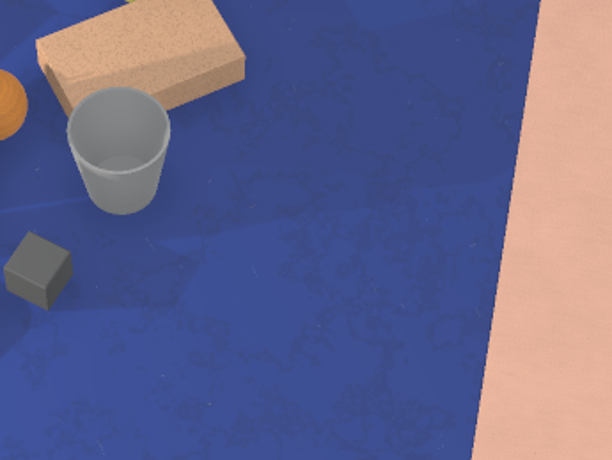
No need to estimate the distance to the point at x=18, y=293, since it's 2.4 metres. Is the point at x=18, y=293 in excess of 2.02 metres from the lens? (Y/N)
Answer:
Y
